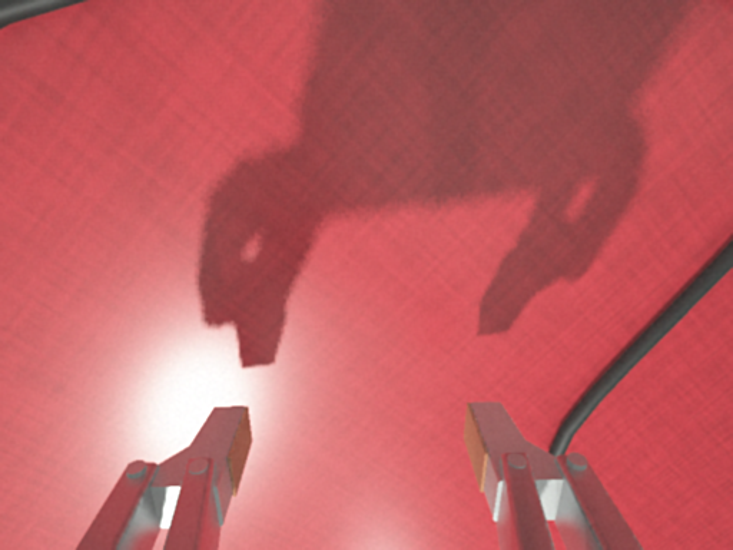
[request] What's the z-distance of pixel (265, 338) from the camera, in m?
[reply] 0.149 meters.
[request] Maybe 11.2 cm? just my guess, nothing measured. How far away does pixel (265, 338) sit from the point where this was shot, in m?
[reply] 0.149 meters.
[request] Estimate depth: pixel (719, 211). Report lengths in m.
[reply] 0.153 meters.
